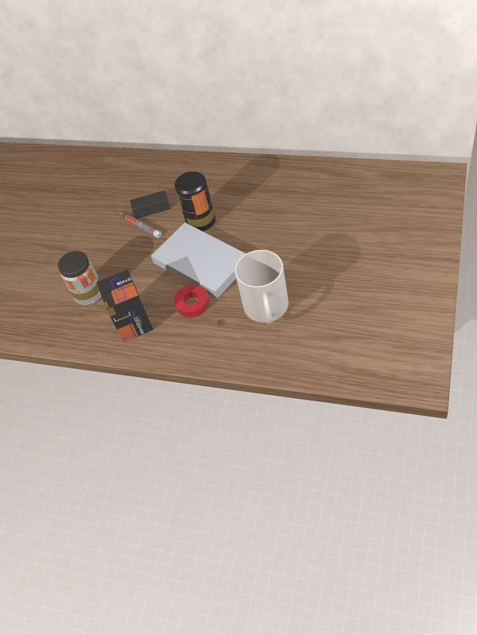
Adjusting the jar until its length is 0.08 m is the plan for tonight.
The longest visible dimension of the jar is 0.11 m.
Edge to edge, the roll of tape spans 0.07 m.
